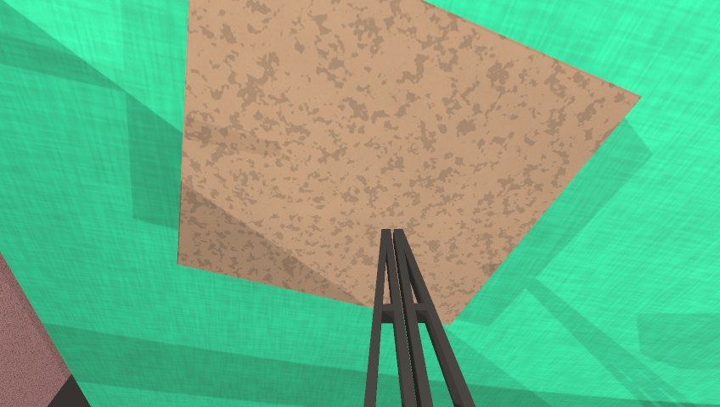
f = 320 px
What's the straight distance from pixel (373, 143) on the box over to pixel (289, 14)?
The direct distance between pixel (373, 143) on the box and pixel (289, 14) works out to 2 in.
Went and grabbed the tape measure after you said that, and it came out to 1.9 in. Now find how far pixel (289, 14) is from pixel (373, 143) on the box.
Taking depth into account, pixel (373, 143) on the box and pixel (289, 14) are 1.9 in apart.
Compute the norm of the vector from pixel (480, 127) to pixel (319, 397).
Pixel (480, 127) and pixel (319, 397) are 10.7 in apart.
